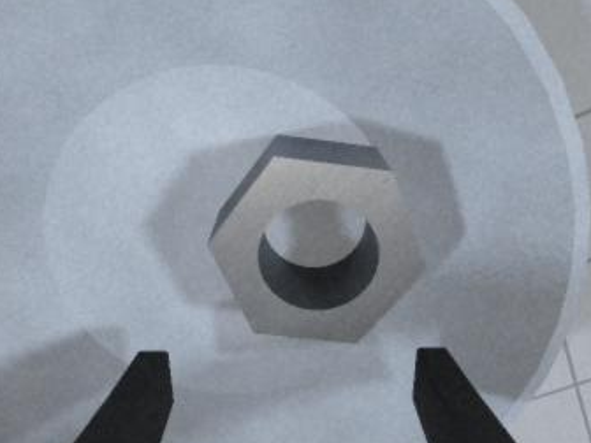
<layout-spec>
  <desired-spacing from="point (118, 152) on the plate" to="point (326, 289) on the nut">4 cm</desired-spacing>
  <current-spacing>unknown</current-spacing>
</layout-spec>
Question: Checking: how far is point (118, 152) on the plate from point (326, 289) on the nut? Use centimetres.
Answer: It comes to 6 cm.

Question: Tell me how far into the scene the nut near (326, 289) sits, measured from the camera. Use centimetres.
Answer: 12 cm or so.

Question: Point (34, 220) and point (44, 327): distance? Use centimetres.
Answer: It comes to 3 cm.

